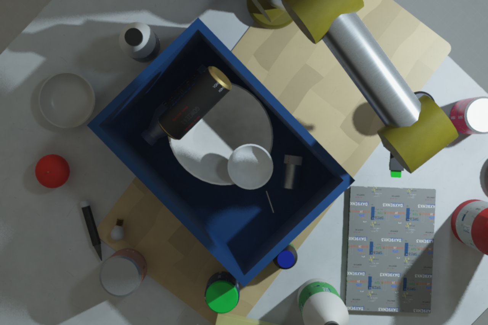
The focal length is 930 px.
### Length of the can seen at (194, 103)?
Maybe 0.14 m.

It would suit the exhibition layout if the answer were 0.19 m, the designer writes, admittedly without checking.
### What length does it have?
About 0.14 m, I think.

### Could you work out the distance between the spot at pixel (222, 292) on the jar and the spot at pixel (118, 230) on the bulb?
The distance is about 0.23 m.

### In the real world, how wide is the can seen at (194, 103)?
0.05 m wide.

